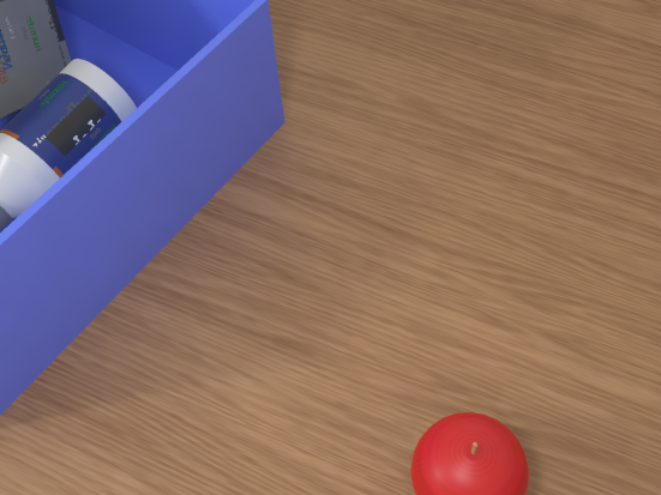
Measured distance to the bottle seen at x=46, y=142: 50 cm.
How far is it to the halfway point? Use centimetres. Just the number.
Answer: 25
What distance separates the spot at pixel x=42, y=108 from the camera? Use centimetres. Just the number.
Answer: 50.7
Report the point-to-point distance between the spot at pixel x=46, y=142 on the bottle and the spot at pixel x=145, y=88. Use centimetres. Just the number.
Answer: 11.6
